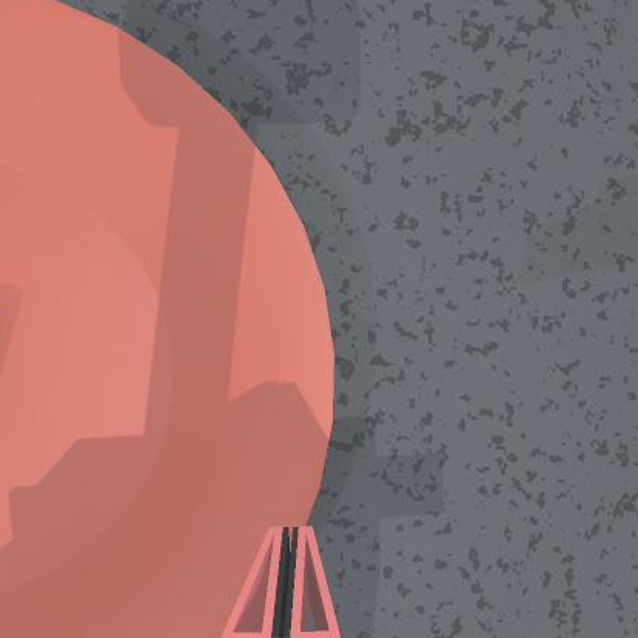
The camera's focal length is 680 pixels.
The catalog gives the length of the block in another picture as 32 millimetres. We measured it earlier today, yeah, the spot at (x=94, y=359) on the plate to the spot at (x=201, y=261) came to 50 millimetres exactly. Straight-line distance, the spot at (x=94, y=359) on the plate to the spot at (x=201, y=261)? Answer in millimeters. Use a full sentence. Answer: Between the spot at (x=94, y=359) on the plate and the spot at (x=201, y=261), the distance is 50 millimetres.
